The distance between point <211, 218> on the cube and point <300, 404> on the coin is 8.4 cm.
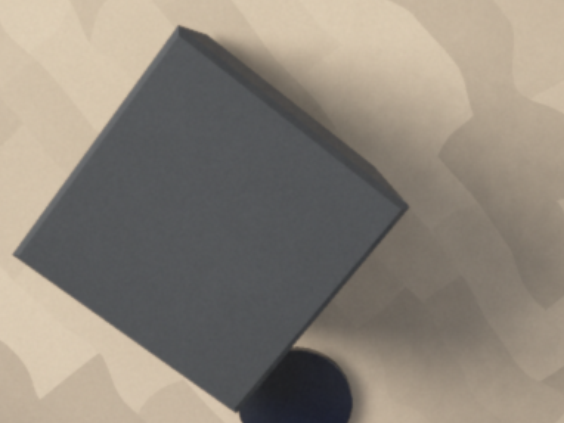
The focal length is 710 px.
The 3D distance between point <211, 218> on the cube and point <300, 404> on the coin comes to 8.4 cm.
